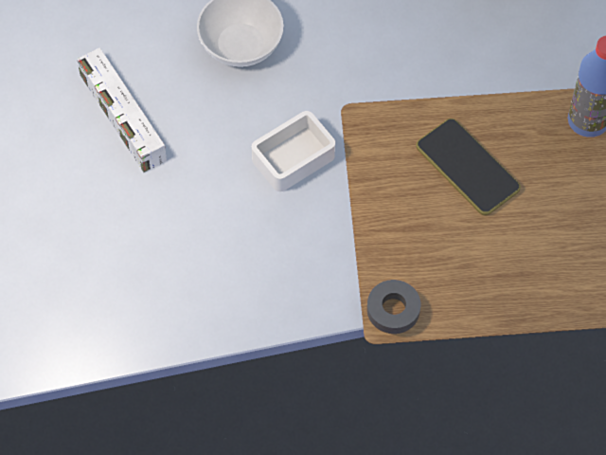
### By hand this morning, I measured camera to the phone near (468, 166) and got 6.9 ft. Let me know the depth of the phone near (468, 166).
I'll go with the given 6.9 ft.

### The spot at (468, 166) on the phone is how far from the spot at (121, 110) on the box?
Straight line: 1.3 ft.

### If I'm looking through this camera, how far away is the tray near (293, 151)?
The camera is 6.9 ft from the tray near (293, 151).

